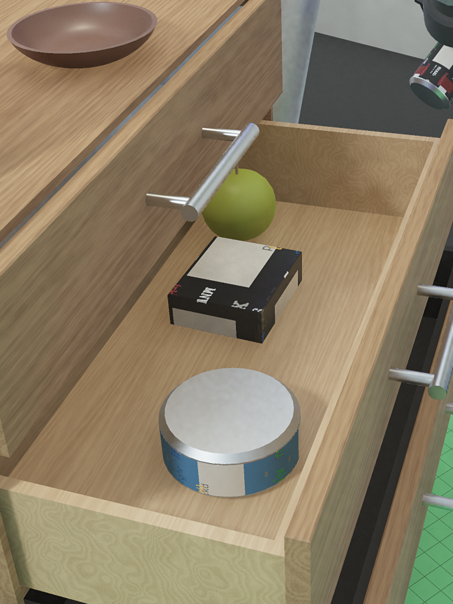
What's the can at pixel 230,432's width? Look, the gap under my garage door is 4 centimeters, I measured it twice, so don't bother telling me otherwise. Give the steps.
Depth ~ 56.9 cm
Edge pixels: (160, 434), (300, 431)
Apparent size = sqrt((300 - 160)**2 + (434 - 431)**2) = 140 px
Focal length ~ 970 px
Actual size = depth * apparent size / focal length = 56.9 * 140 / 970 = 8.2 cm
